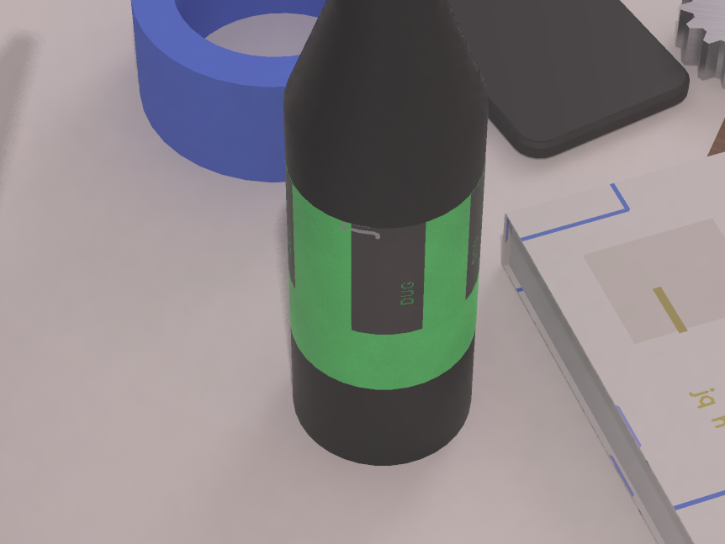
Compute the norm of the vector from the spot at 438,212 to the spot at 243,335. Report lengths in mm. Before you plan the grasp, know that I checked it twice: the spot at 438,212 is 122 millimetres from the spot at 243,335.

122 millimetres.

